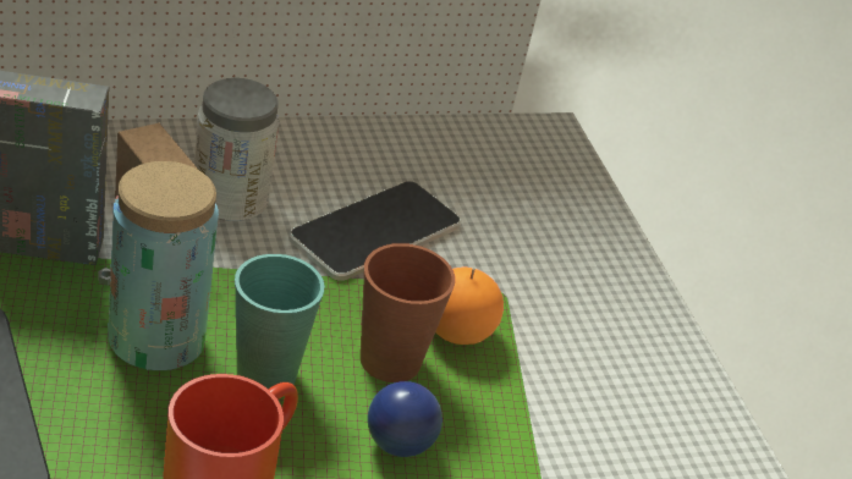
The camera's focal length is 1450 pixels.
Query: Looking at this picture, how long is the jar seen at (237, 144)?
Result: 4.9 in
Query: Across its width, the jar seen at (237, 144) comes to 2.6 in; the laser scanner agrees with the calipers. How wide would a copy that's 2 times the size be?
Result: 5.2 in
